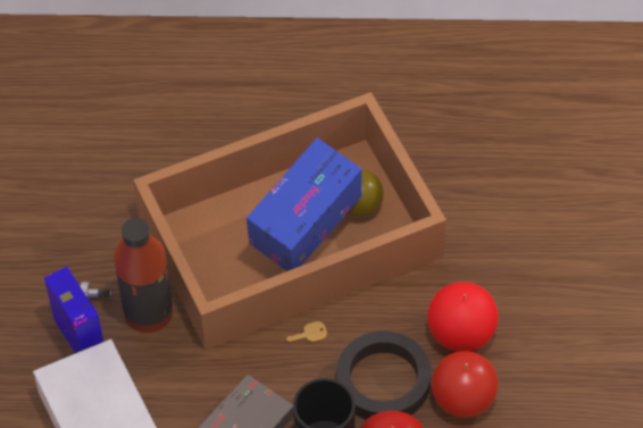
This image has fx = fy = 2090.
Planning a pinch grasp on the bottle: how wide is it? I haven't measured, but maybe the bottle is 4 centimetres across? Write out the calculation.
Depth ≈ 229.1 cm
Edges: (117, 279), (167, 271)
Size in pixels = √((167 − 117)² + (279 − 271)²) = 51 px
Real size = depth × size in pixels / focal length = 229.1 × 51 / 2090 = 5.6 cm
